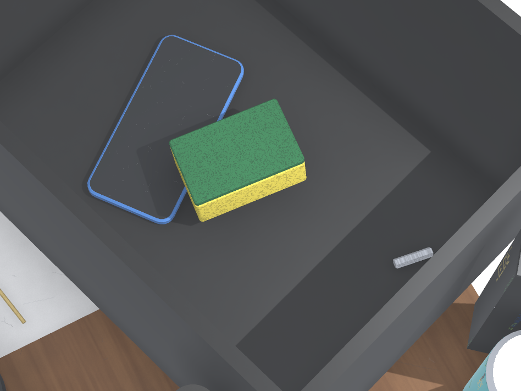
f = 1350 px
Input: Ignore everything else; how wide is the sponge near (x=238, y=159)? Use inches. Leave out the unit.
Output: 3.6
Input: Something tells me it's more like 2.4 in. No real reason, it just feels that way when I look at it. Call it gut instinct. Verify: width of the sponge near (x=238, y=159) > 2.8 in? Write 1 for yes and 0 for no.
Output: 1
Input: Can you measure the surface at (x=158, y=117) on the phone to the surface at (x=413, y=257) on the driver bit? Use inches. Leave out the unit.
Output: 9.1
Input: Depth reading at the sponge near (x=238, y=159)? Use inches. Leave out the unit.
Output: 40.3
